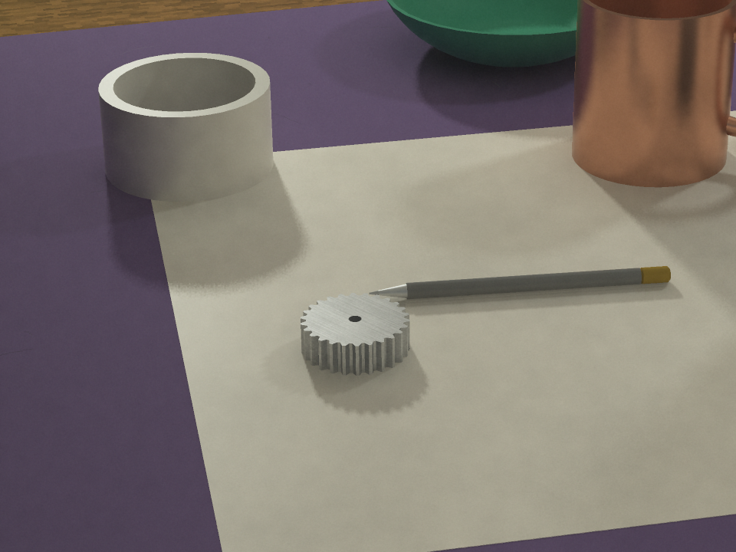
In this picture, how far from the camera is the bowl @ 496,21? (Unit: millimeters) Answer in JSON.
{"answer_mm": 1229}
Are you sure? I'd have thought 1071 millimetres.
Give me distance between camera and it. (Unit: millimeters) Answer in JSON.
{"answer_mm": 1229}
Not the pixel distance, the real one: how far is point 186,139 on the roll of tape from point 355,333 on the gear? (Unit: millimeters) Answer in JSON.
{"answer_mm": 192}
